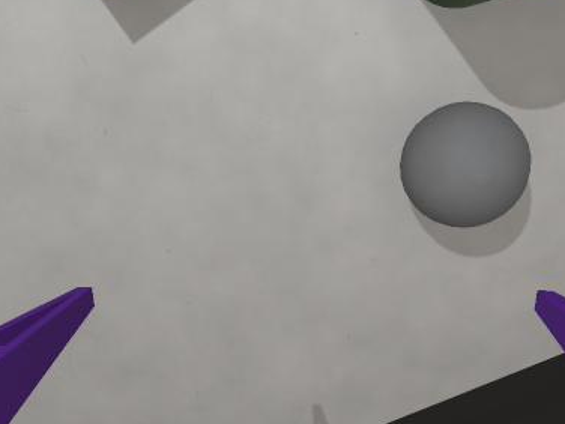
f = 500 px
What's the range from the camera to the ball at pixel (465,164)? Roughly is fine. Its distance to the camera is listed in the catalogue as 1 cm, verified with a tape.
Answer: About 23 cm, going by the photo. Is 1 cm a typo?
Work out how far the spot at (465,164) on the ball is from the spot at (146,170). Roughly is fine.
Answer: 18 cm
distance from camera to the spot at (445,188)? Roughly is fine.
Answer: 24 cm
